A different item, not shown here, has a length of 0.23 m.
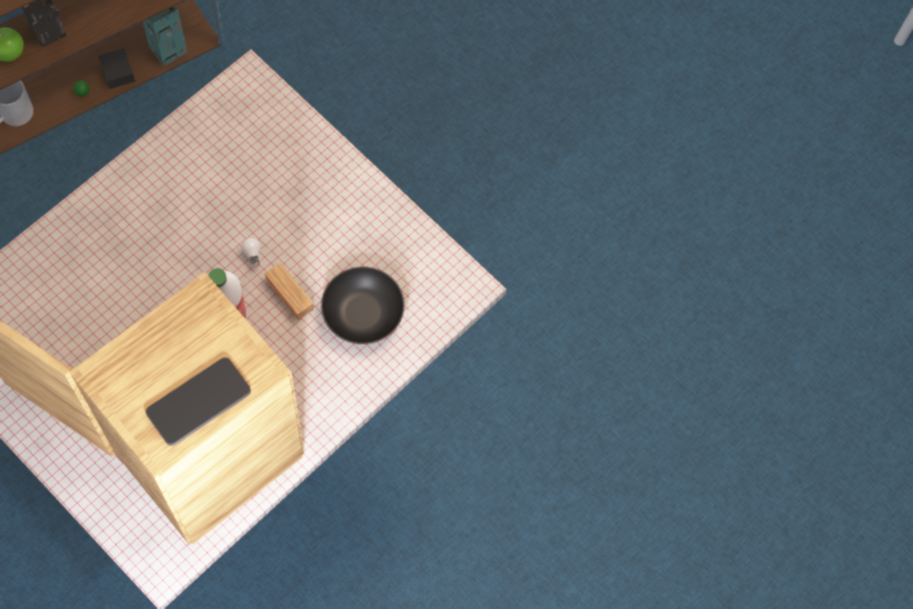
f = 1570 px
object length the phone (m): 0.14
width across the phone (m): 0.07
